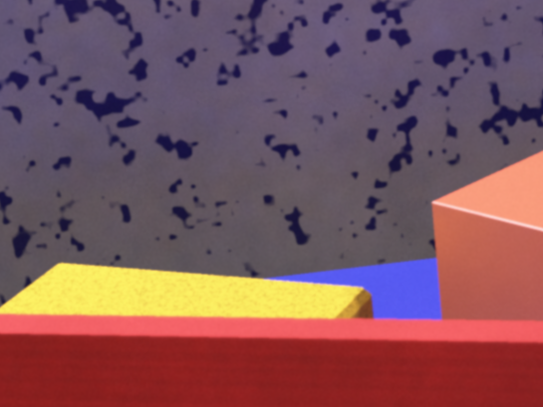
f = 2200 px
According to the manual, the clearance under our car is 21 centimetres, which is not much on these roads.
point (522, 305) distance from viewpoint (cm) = 54
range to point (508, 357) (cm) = 40.8
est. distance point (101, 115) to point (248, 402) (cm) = 29.8
